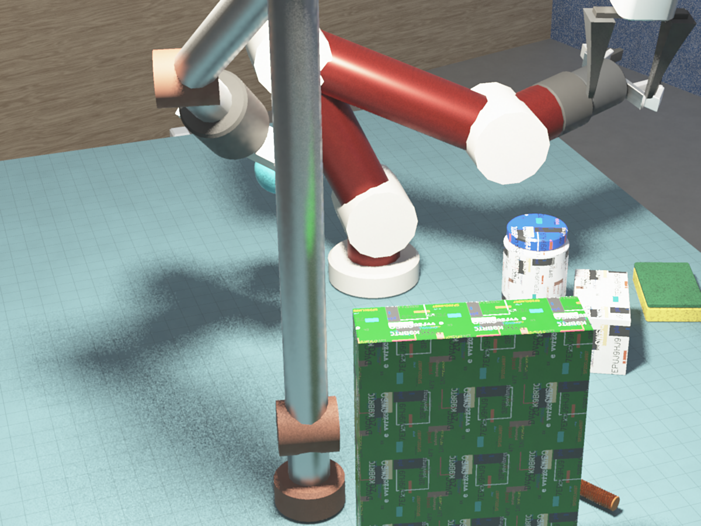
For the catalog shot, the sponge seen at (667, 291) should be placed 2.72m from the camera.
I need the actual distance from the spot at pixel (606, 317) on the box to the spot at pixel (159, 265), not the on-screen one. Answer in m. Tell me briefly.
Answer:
Around 0.608 m.
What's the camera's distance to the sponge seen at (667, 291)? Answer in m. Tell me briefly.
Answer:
1.631 m.
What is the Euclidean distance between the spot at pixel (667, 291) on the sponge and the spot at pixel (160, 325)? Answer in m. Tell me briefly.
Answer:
Roughly 0.622 m in a straight line.
